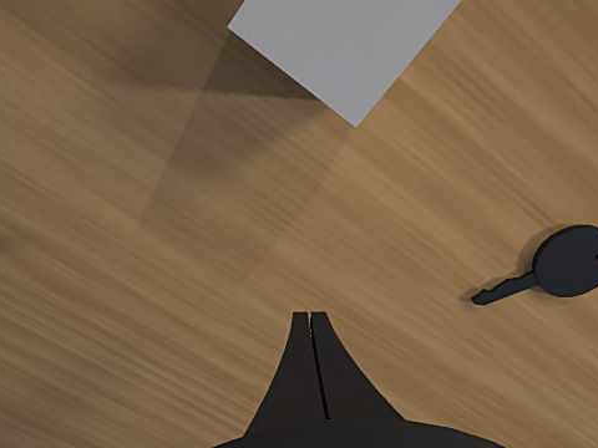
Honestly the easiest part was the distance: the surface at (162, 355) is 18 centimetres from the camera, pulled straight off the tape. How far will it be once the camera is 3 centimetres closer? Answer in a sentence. That would be 15 centimetres.
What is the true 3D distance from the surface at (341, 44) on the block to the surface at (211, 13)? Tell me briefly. Straight line: 4.4 centimetres.
